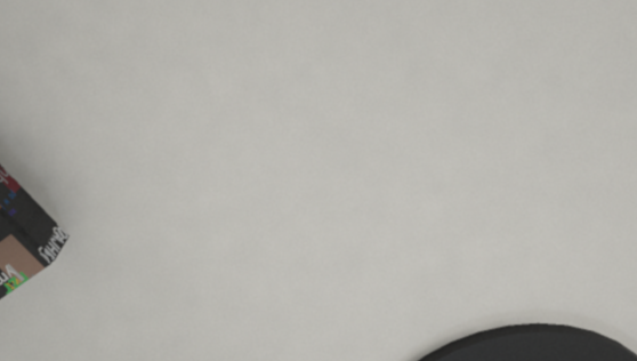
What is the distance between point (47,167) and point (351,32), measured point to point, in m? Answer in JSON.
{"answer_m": 0.08}
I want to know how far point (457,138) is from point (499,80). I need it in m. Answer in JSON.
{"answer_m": 0.016}
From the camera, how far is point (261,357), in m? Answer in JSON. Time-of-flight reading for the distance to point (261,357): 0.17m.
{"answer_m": 0.17}
